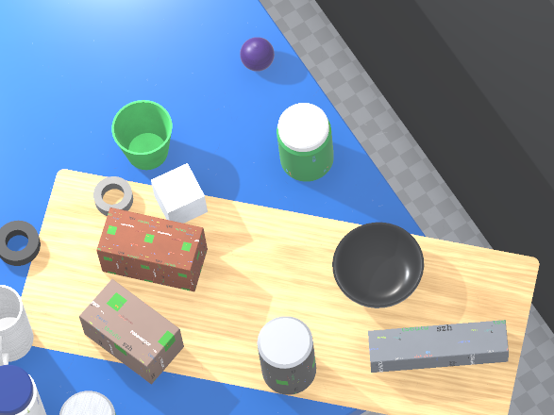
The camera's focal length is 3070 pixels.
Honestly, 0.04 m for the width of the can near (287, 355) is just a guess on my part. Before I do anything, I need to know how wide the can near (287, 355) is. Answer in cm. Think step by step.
Depth ≈ 407.2 cm
Edges: (259, 360), (313, 351)
Apparent size = √((313 − 259)² + (360 − 351)²) = 55 px
Actual size = depth × apparent size / focal length = 407.2 × 55 / 3070 = 7.3 cm
